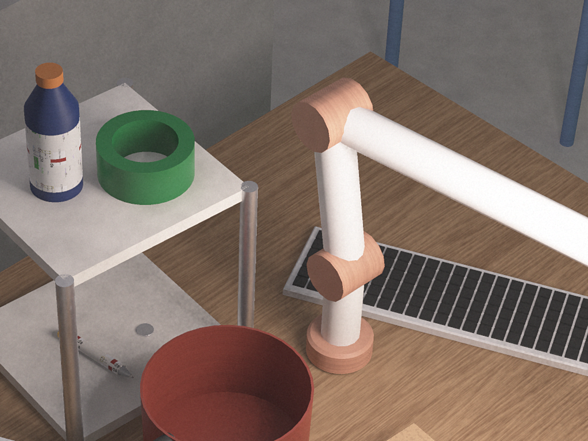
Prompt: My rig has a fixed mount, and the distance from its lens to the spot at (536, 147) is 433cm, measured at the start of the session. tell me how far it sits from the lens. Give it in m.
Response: 4.33 meters

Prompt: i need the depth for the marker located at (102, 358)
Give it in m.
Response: about 2.69 meters

